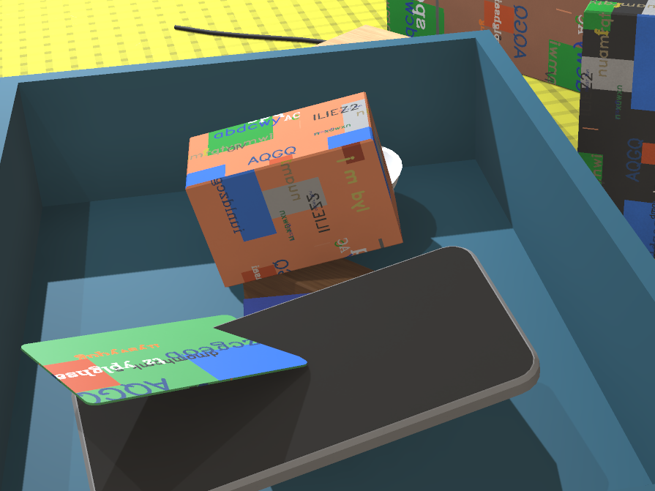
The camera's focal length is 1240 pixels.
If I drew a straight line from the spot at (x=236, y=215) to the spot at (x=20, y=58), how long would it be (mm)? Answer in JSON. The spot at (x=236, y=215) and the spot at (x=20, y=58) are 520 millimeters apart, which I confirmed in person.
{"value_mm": 520}

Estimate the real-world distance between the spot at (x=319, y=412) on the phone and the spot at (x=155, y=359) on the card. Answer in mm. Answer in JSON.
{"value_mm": 73}

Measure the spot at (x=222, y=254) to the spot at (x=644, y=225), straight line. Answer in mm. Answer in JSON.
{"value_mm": 253}

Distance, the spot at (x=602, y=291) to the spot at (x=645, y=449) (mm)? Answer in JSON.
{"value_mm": 81}

